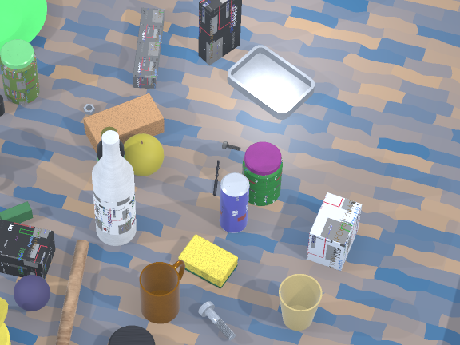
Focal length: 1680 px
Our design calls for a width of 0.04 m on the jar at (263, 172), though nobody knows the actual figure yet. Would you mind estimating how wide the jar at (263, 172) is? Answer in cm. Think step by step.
Distance from the camera ≈ 313.1 cm
Edge pixels: (242, 173), (281, 173)
Size in pixels = 281 - 242 = 39 px
Actual size = distance from the camera × size in pixels / focal length = 313.1 × 39 / 1680 = 7.3 cm
